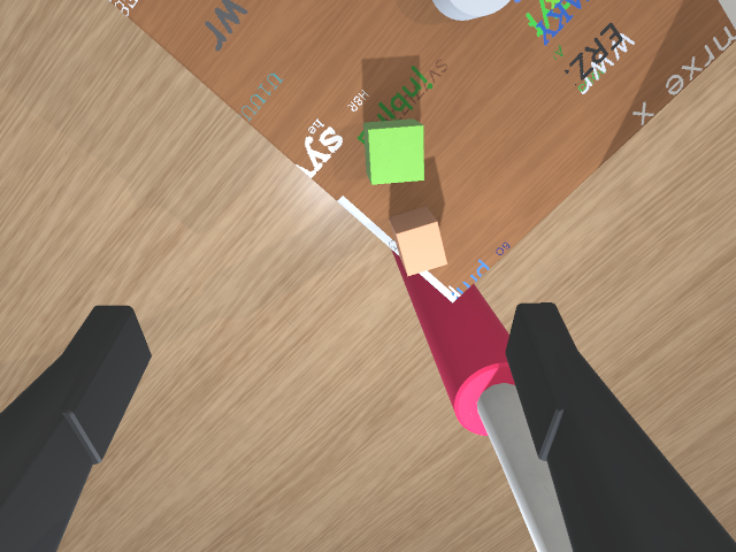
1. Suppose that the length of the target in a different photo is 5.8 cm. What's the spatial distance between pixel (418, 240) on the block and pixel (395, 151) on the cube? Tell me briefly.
That's roughly 7 cm.
